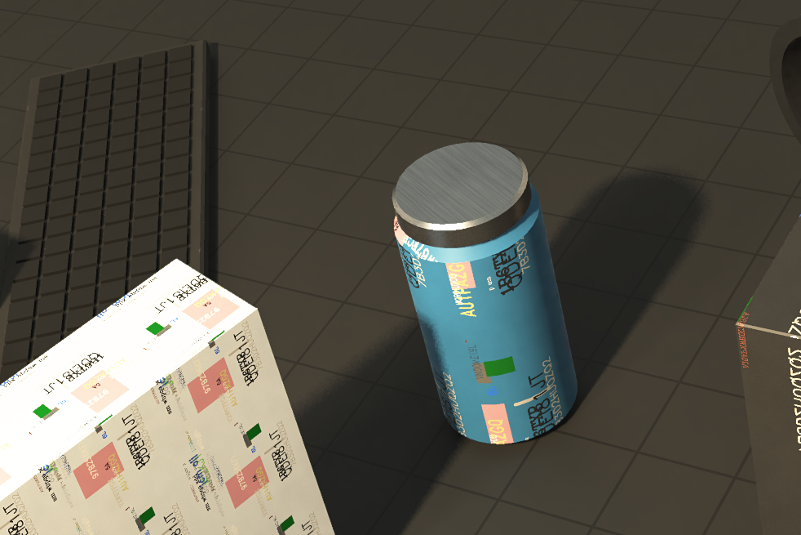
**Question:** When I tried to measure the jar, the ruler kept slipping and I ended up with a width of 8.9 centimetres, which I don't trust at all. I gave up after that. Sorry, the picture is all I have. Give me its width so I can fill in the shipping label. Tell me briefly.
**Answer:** I'd put it at 7.1 centimetres.

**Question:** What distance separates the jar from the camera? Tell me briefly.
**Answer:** Its depth is about 91.6 centimetres.

